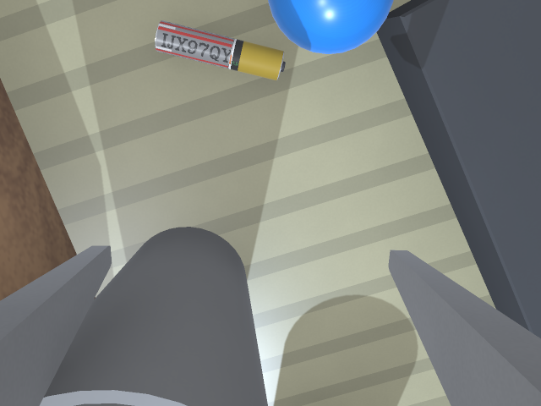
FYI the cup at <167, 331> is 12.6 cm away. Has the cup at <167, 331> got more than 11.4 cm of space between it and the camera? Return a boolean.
True
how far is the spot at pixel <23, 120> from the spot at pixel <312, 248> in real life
Straight line: 14.3 cm.
